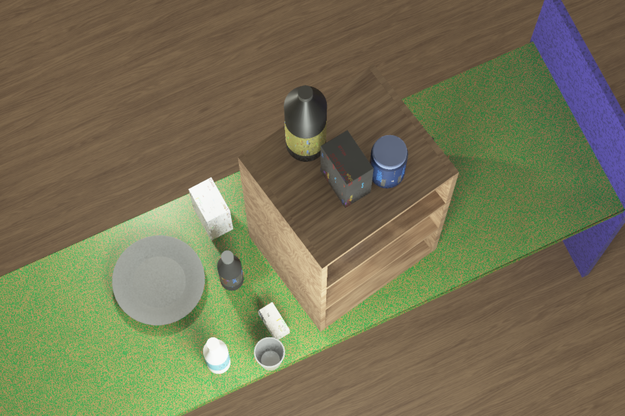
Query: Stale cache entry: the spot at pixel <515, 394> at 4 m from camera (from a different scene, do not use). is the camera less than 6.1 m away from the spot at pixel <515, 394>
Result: Yes.
